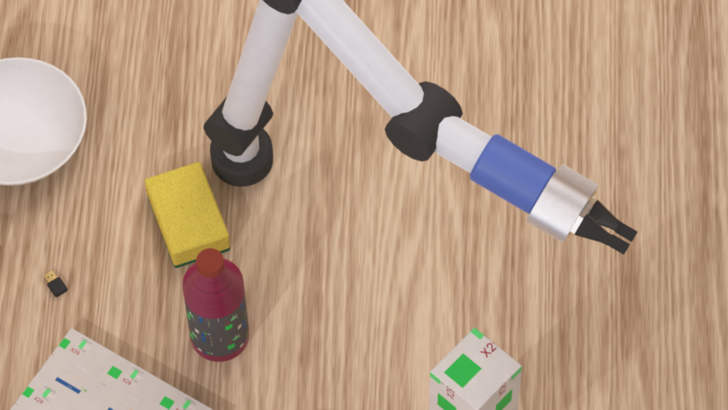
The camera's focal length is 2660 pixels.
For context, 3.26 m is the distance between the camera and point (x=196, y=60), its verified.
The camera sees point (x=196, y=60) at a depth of 3.26 m.
